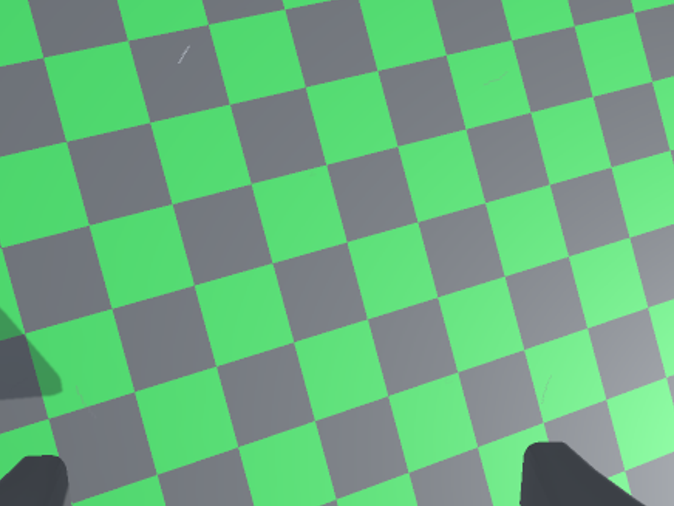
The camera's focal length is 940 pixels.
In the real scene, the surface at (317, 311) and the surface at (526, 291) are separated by 4 cm, point to point.
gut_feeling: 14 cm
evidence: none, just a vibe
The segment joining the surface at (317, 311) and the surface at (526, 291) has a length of 4 cm.
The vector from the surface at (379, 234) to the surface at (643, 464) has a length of 7 cm.
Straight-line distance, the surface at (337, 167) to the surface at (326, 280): 2 cm.
